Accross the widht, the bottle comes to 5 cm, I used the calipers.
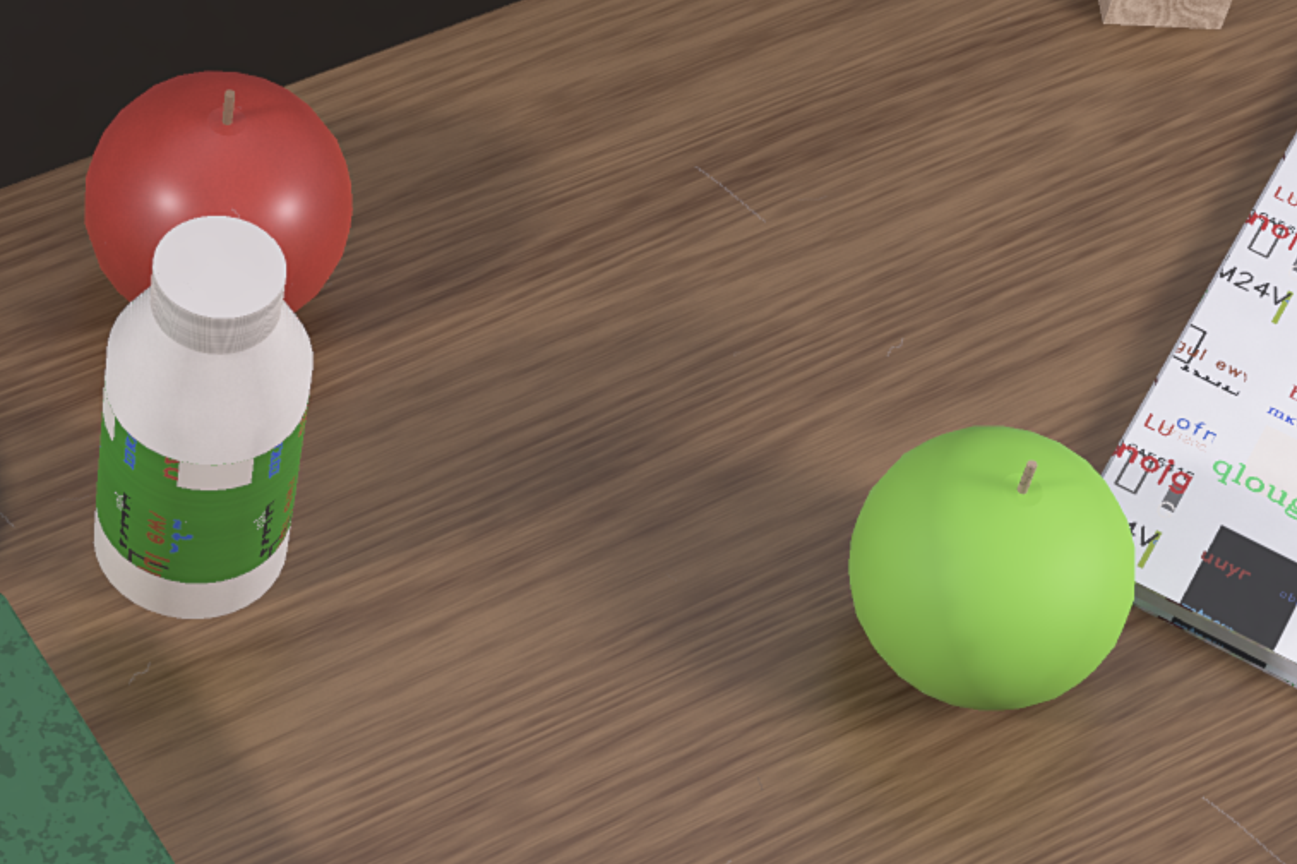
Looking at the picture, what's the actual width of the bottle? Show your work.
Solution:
True size ~ 5.0 cm (as stated)
No estimate is needed, so the answer is 5.0 cm.
